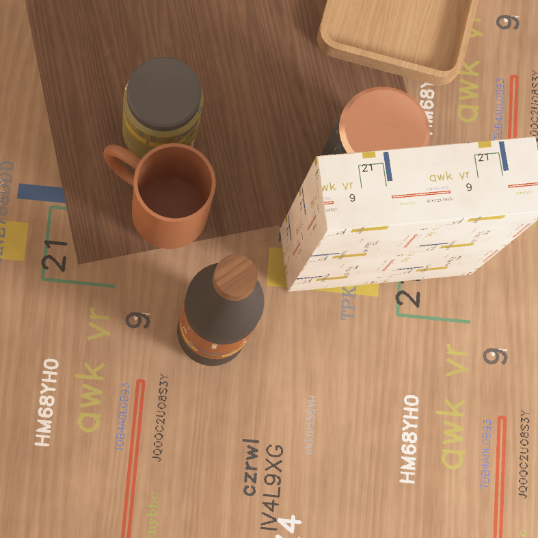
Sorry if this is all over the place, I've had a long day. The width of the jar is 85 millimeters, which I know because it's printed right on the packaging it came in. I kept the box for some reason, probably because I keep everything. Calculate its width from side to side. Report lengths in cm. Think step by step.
Real size ≈ 8.5 cm (your figure)
No estimate is needed, so the answer is 8.5 cm.
